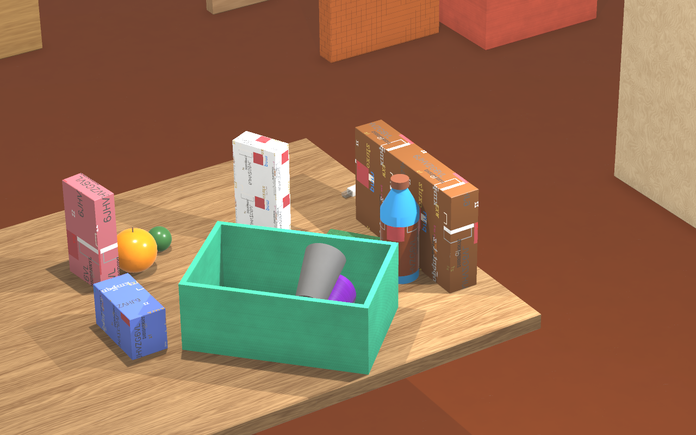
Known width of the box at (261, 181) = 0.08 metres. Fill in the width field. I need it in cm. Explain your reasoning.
Actual size = 8.0 cm, as given
There's nothing to calculate: the width is 8.0 cm.
